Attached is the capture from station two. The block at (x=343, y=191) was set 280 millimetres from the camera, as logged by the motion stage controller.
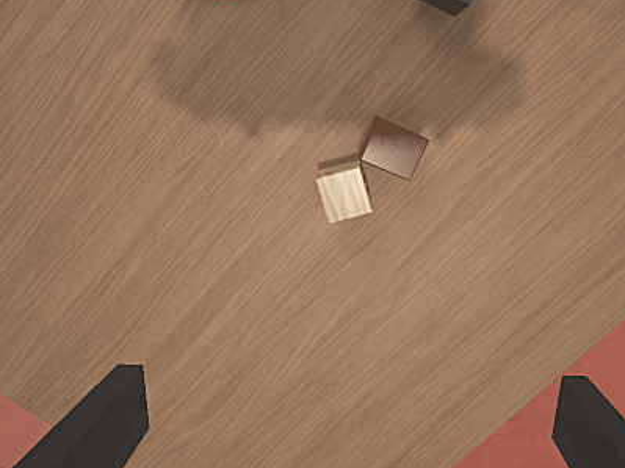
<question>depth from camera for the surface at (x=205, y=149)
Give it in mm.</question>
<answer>~314 millimetres</answer>
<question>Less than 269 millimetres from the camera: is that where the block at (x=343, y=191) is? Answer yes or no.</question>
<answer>no</answer>
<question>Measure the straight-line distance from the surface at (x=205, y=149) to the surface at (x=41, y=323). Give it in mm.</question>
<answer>~226 millimetres</answer>
